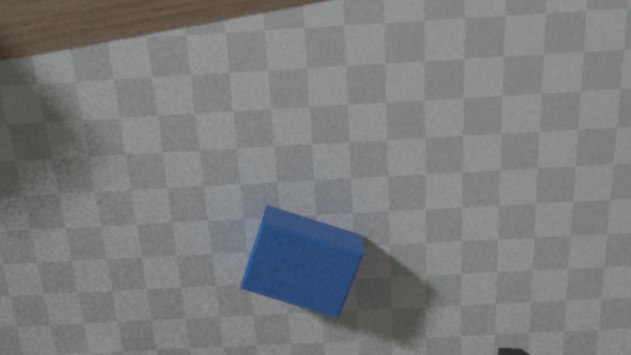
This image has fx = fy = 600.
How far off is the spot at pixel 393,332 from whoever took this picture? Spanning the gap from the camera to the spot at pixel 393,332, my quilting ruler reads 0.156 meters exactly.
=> 0.156 meters
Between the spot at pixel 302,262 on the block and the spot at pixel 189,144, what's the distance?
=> 0.039 meters
